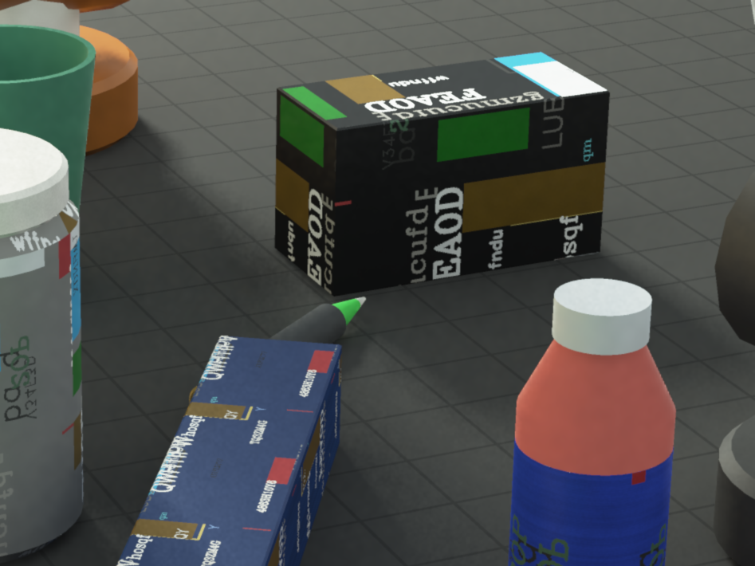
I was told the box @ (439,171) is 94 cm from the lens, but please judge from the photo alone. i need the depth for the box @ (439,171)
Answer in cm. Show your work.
Actual size ≈ 9.3 cm
Edges: (428, 67), (456, 276)
Size in the image = √((456 - 428)² + (276 - 67)²) = 211 px
Focal length ≈ 2860 px
Distance = focal length × actual size / size in the image = 2860 × 9.3 / 211 = 126.1 cm
